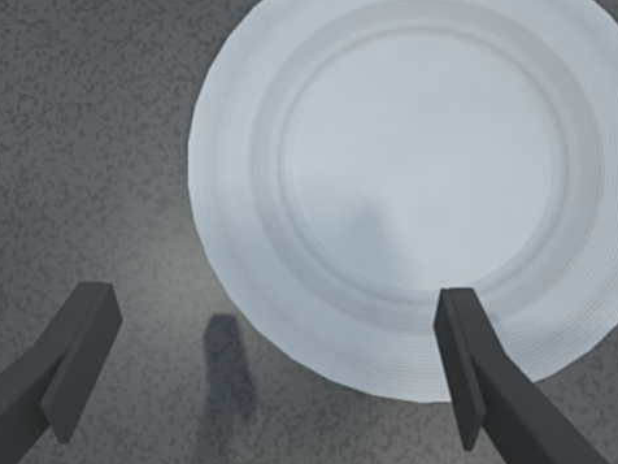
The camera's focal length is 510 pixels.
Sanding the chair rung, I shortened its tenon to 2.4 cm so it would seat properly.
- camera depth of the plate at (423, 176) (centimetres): 19.8
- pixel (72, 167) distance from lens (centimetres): 21.2
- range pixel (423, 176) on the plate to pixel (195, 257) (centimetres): 9.6
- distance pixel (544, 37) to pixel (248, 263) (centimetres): 14.4
